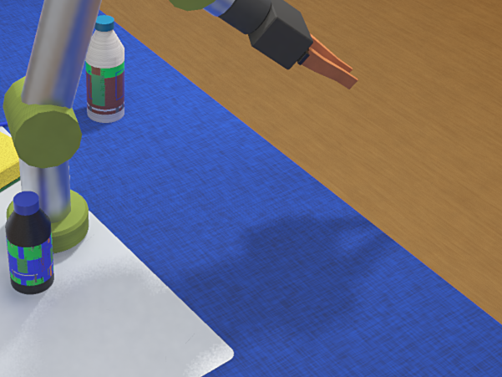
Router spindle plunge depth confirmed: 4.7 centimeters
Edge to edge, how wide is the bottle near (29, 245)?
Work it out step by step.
Distance ~ 104.9 cm
Endpoints: (6, 244), (51, 240)
Size in pixels = sqrt((51 - 6)**2 + (244 - 240)**2) = 45 px
Focal length ~ 880 px
True size = distance * size in pixels / focal length = 104.9 * 45 / 880 = 5.4 cm
